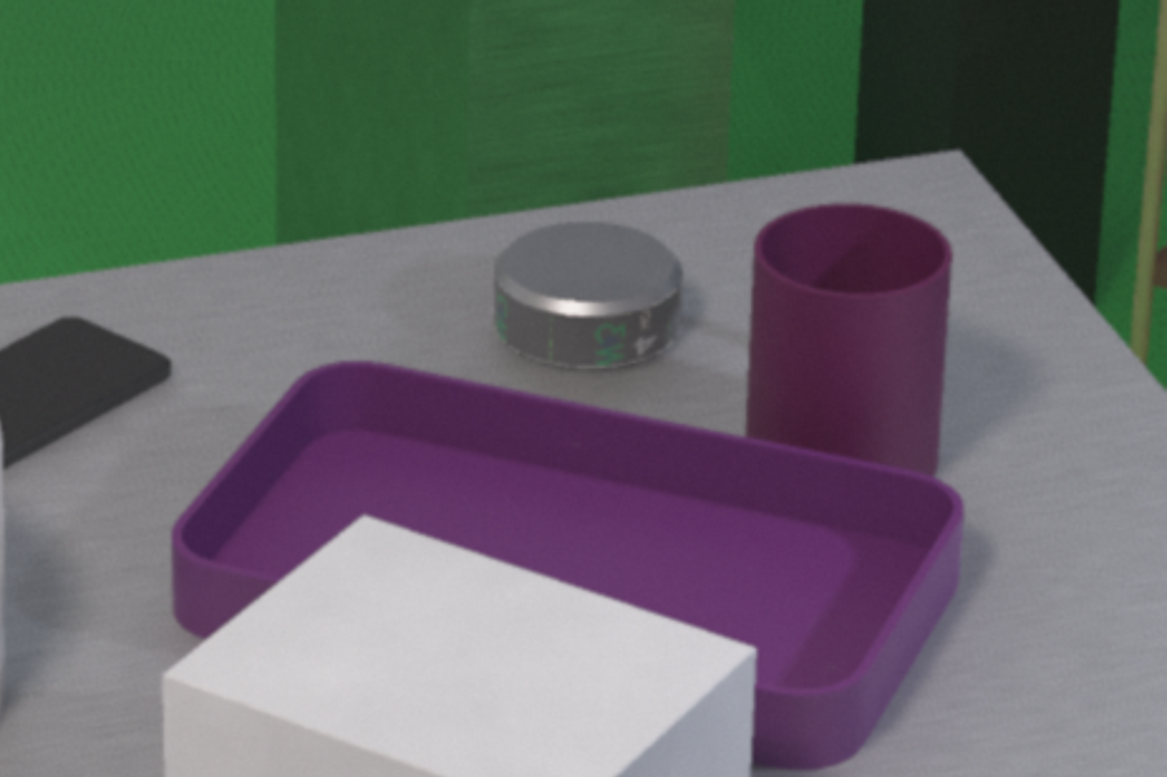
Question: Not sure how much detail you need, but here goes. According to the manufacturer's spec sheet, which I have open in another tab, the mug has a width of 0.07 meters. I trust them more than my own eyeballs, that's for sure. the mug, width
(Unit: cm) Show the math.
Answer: Physical size = 7.0 cm (your figure)
Answer: 7.0 cm
